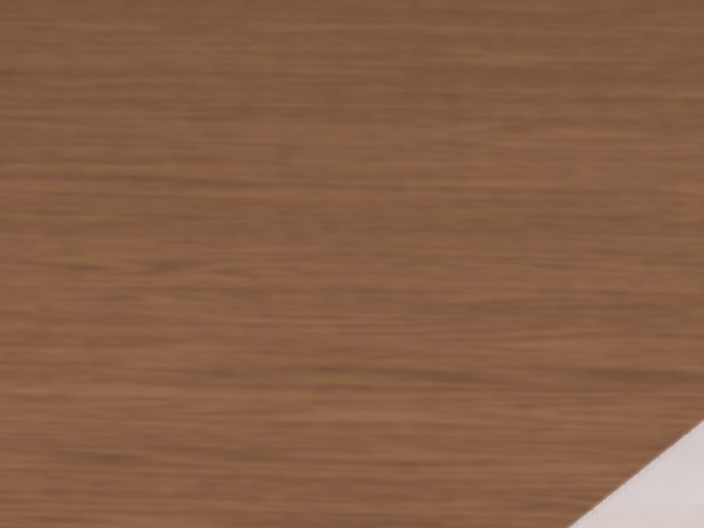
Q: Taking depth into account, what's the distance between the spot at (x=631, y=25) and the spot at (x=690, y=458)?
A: approx 269.9 centimeters
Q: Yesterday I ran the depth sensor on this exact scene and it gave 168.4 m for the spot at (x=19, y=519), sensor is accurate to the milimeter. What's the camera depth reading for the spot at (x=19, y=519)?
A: I think there's been a mix-up: it looks like 168.4 centimeters, not 168.4 m.
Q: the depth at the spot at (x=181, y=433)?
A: Close to 182 centimeters.
